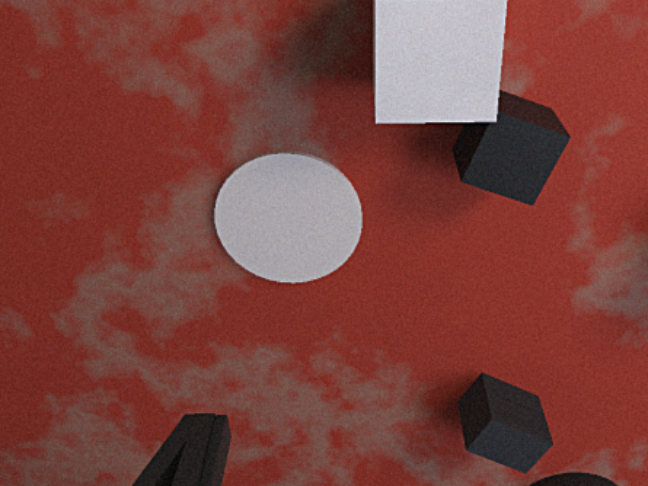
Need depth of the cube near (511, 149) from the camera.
Roughly 349 mm.
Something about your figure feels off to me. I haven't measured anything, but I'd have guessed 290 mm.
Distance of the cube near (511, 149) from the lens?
Roughly 349 mm.
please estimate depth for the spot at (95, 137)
Roughly 399 mm.
